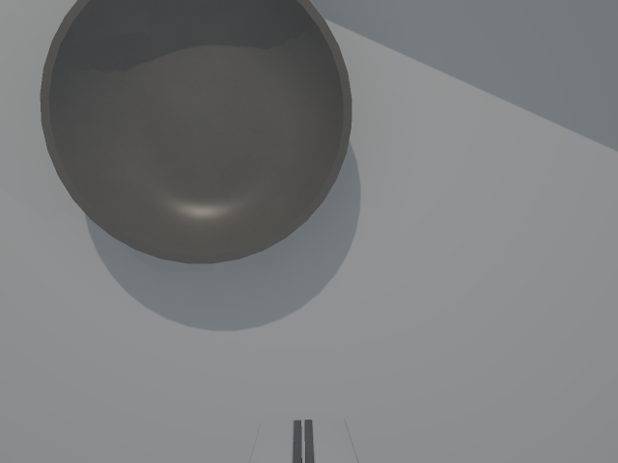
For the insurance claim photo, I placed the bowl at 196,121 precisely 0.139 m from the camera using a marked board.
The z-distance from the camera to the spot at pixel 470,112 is 0.143 m.
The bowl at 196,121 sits 0.139 m from the camera.
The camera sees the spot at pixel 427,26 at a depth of 0.141 m.
